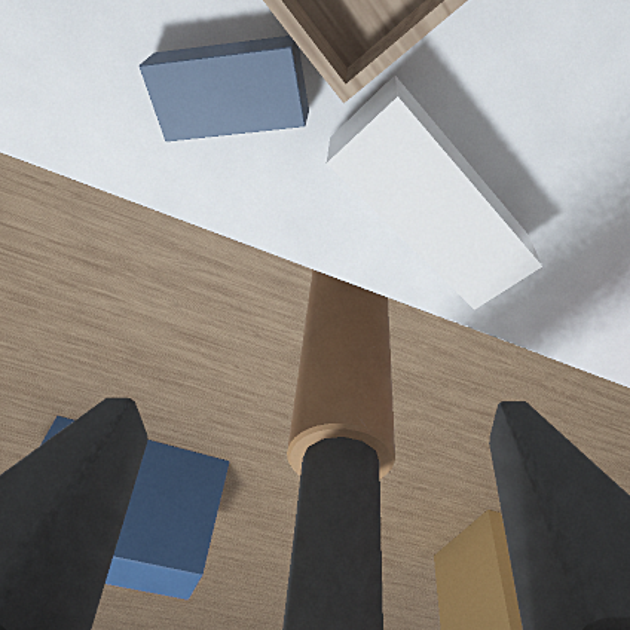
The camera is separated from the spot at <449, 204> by 265 mm.
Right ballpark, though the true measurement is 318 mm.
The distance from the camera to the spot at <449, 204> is 318 mm.
